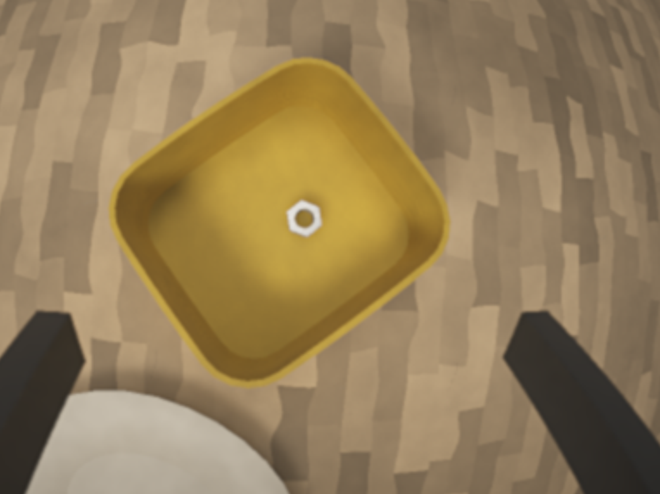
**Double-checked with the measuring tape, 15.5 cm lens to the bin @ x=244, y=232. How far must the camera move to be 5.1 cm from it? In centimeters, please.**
10.4

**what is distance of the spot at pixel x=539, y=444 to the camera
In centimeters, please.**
17.1

